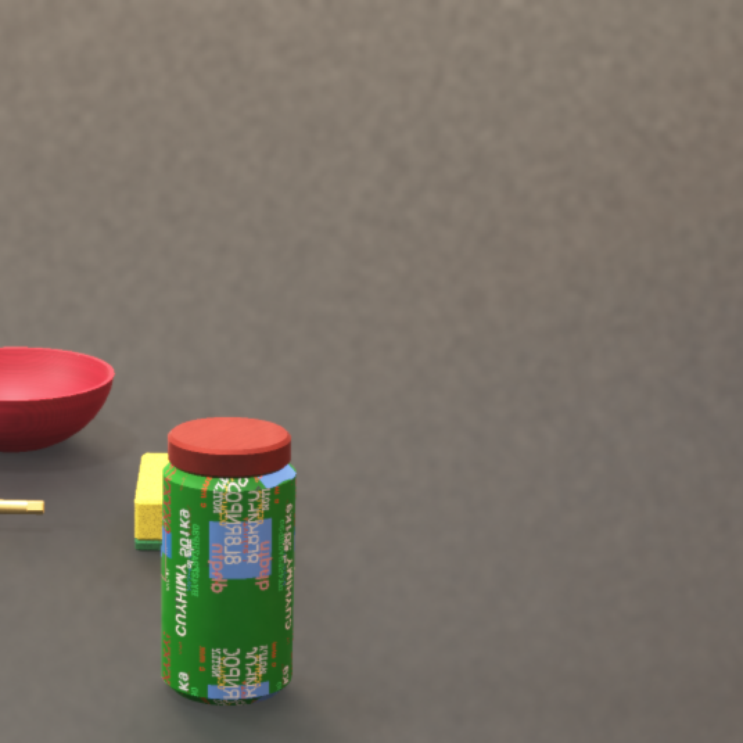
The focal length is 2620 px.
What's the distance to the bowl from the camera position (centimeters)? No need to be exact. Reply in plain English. The distance from the camera to the bowl is 184 cm.
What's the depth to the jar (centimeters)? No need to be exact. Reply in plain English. The z-distance from the camera to the jar is 130 cm.
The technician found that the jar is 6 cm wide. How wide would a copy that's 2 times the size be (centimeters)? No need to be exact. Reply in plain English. It works out to 12 cm.
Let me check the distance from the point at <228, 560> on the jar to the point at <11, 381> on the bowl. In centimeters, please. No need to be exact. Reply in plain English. The point at <228, 560> on the jar and the point at <11, 381> on the bowl are 51 cm apart.
